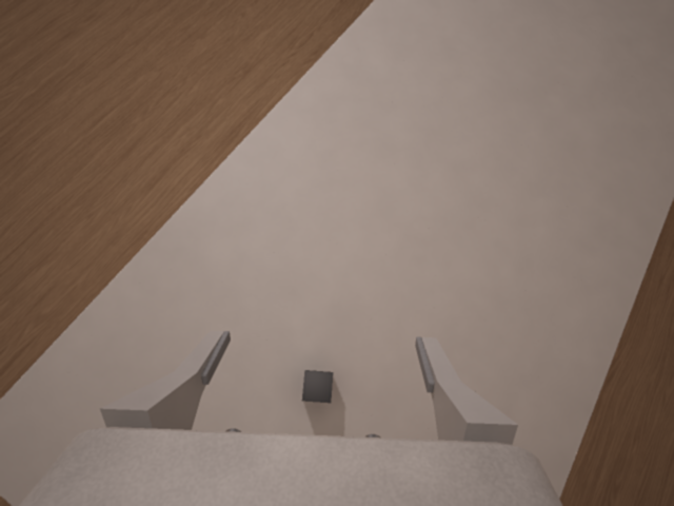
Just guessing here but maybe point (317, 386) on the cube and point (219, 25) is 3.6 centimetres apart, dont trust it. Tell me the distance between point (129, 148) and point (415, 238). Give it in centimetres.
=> 123.9 centimetres
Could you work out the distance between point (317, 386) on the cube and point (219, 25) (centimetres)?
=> 164.7 centimetres
